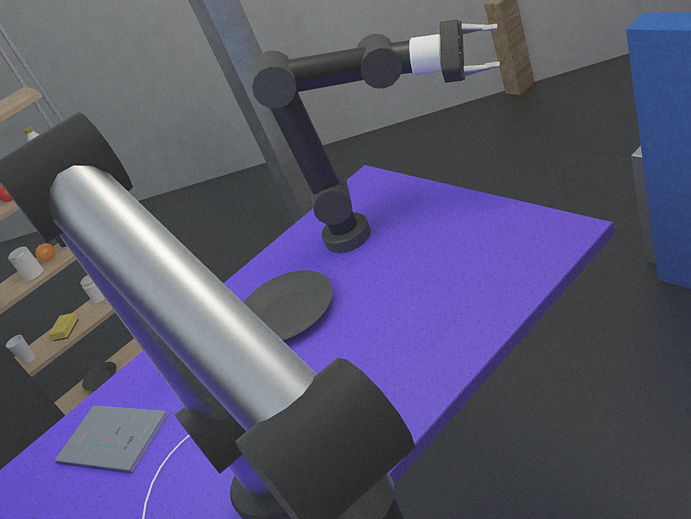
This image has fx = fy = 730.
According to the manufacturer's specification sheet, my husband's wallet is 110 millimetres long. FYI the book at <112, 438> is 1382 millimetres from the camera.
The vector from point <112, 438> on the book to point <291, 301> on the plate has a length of 439 millimetres.
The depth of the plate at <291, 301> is 1532 millimetres.
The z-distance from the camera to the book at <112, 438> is 1382 millimetres.
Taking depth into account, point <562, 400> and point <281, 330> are 1065 millimetres apart.
